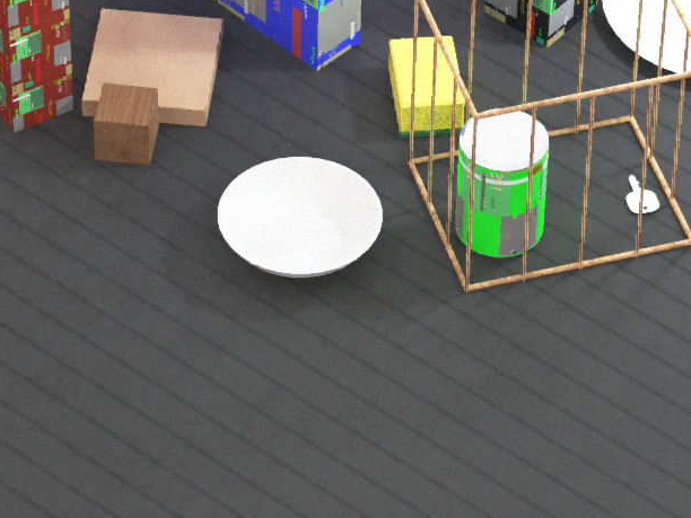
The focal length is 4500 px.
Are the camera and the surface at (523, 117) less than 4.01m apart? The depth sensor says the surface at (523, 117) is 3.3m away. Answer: Yes
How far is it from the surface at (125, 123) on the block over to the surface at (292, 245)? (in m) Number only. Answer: 0.16
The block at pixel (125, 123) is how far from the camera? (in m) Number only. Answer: 3.37
